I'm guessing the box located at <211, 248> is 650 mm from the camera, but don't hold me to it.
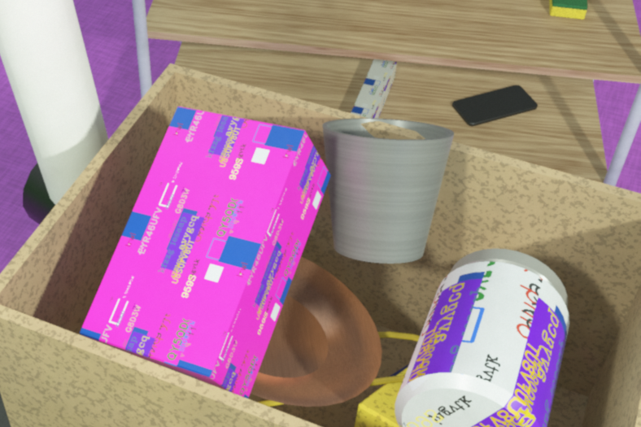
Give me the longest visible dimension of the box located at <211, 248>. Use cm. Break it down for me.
Depth ≈ 57.4 cm
Edge pixels: (163, 366), (256, 121)
Span in pixels = √((256 - 163)² + (366 - 121)²) = 262 px
Focal length ≈ 960 px
Actual span = depth · span in pixels / focal length = 57.4 · 262 / 960 = 15.7 cm
